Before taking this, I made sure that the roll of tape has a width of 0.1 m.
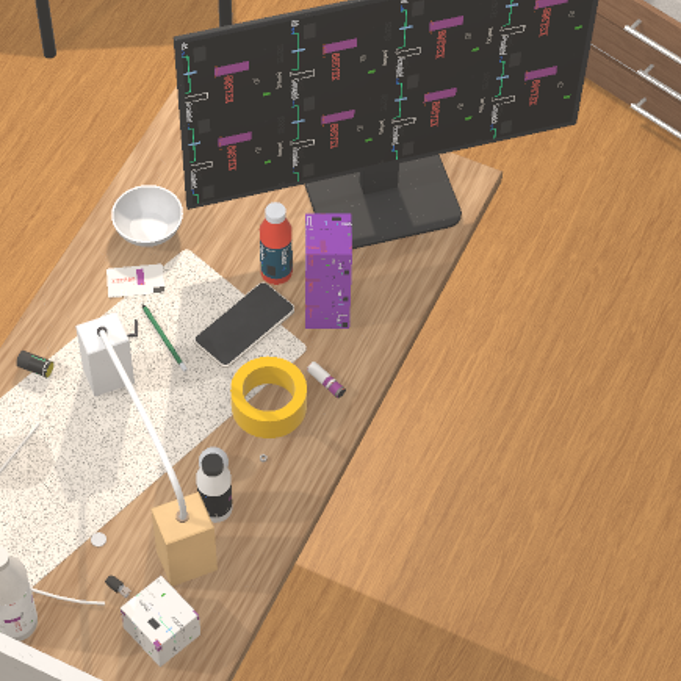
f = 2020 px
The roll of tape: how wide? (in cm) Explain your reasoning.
Physical size ≈ 10.0 cm (from the question)
So the width is 10.0 cm.
